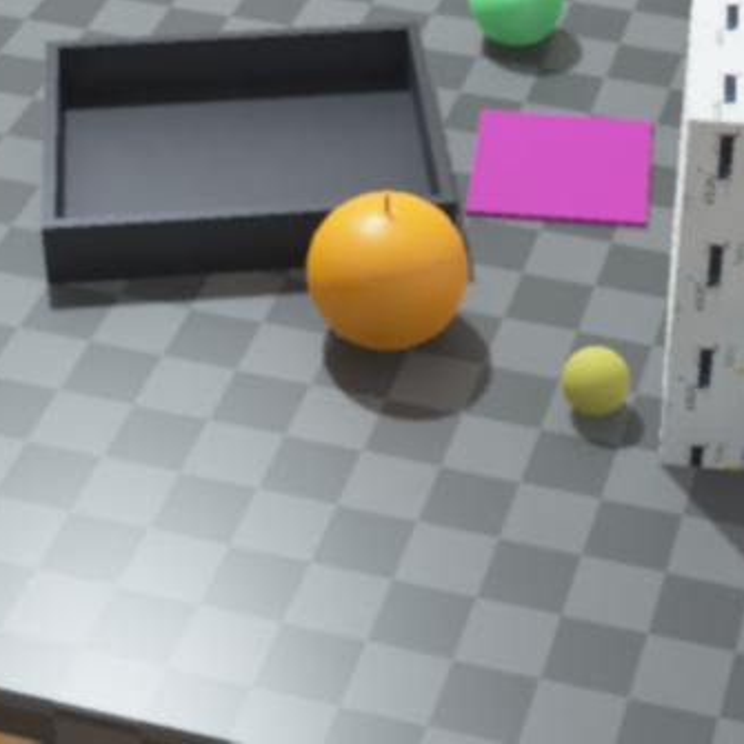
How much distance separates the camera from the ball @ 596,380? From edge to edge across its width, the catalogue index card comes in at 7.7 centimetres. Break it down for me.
Real size: about 3.2 cm
Edge pixels: (562, 380), (629, 380)
Size in pixels = 629 - 562 = 67 px
Focal length: about 2390 px
Depth = focal length * real size / size in pixels = 2390 * 3.2 / 67 = 114.1 cm
